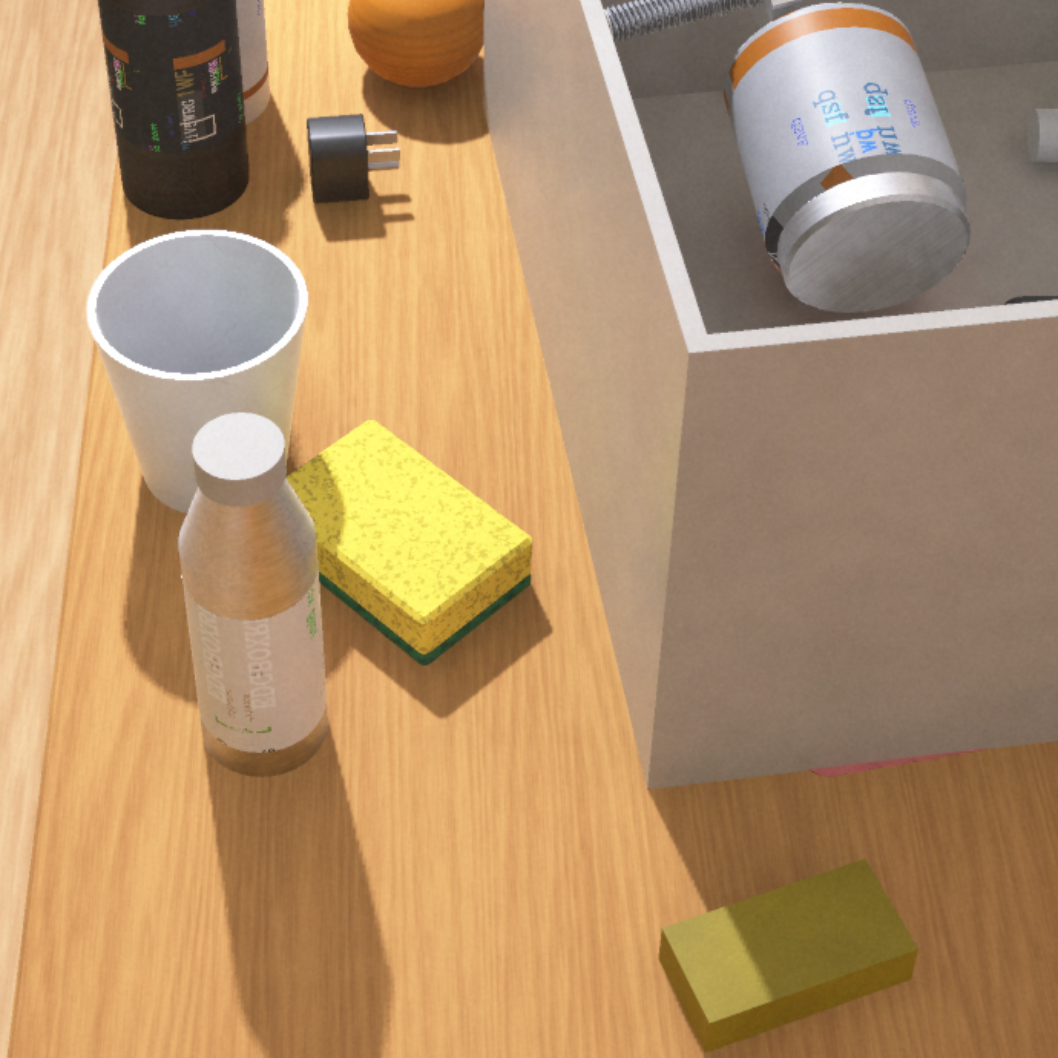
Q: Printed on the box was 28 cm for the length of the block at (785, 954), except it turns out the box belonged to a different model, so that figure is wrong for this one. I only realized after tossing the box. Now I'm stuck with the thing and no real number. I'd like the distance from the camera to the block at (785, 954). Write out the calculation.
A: Real size ≈ 7.9 cm
Edges: (677, 993), (898, 913)
Size in pixels = sqrt((898 - 677)^2 + (993 - 913)^2) = 235 px
Focal length ≈ 2290 px
Distance = focal length * real size / size in pixels = 2290 * 7.9 / 235 = 77.0 cm
